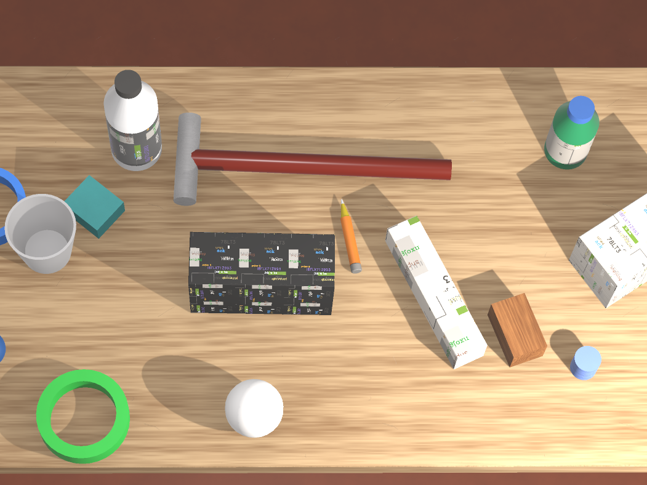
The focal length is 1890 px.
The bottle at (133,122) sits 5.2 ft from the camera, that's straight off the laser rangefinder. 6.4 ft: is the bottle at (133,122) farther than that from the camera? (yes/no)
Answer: no
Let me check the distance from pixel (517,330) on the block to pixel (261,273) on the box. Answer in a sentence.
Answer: I get 0.7 ft.
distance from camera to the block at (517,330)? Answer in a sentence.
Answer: It's 5.3 ft away.
